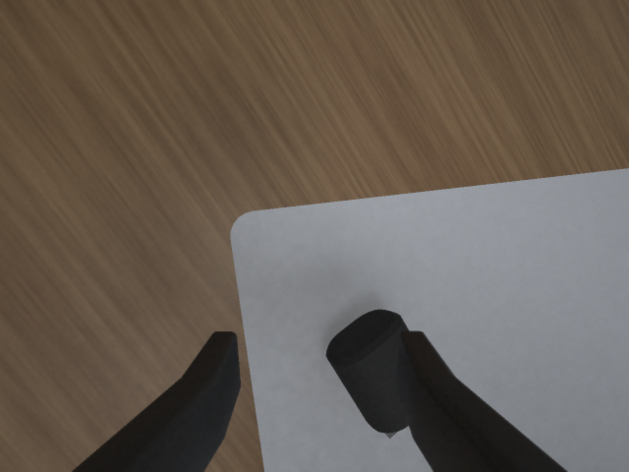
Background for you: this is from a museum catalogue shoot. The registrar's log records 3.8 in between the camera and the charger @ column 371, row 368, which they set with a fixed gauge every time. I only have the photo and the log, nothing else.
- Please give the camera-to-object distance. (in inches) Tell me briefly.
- Based on your figure, 3.8 in.
